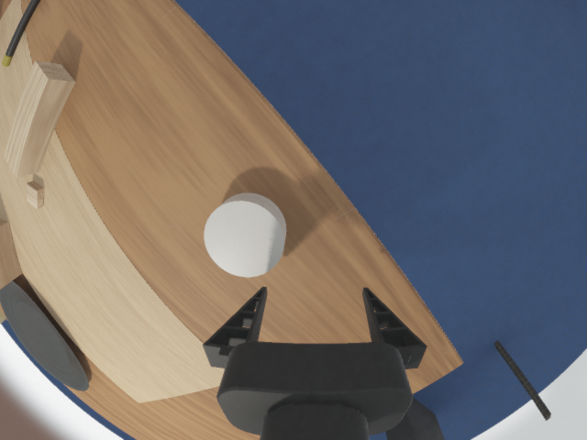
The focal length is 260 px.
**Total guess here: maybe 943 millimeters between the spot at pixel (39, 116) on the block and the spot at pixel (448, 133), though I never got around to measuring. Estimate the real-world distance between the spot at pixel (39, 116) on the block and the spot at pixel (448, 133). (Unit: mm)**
Somewhere around 1309 millimeters.

